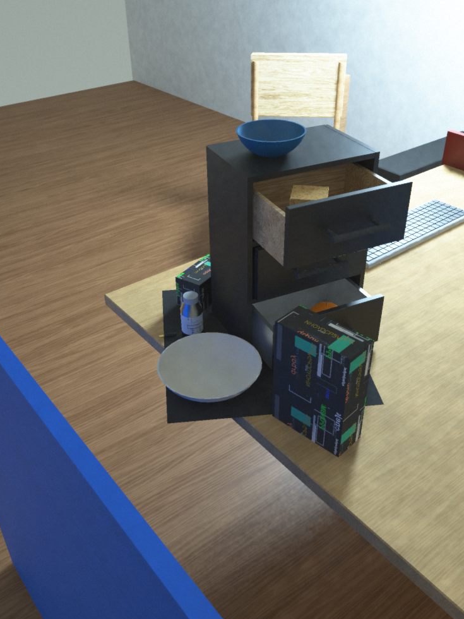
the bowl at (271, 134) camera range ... 1.15 m.
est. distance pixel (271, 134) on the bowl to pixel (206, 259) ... 0.36 m.
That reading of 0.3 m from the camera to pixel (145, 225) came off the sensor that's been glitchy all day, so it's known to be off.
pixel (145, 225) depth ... 3.27 m.
